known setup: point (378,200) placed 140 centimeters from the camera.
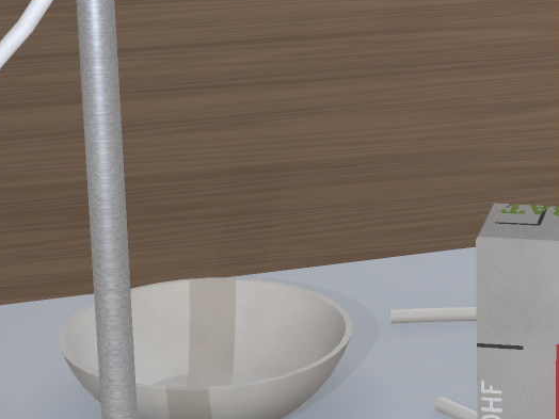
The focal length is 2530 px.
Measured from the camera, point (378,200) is 140 centimeters away.
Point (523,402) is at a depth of 90 centimeters.
